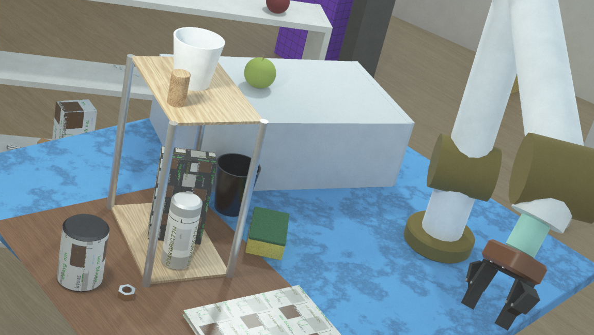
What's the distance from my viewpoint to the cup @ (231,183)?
1.76 m.

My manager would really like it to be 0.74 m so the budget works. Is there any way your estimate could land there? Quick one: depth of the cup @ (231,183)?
1.76 m.

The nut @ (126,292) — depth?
1.53 m.

